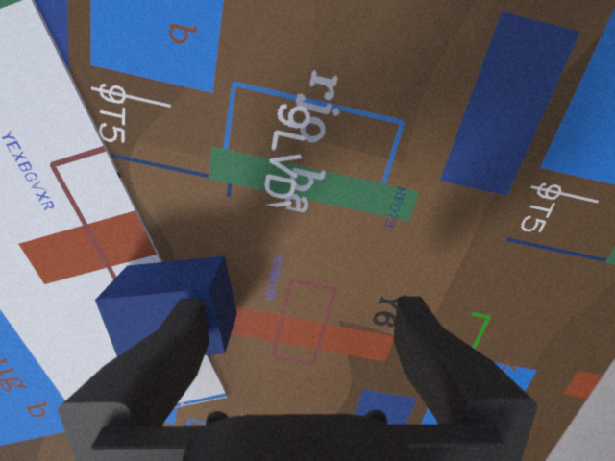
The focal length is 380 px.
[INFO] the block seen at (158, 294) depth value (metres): 0.136
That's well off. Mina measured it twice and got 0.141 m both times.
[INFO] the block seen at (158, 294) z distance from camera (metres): 0.141
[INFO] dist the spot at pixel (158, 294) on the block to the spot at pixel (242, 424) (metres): 0.076
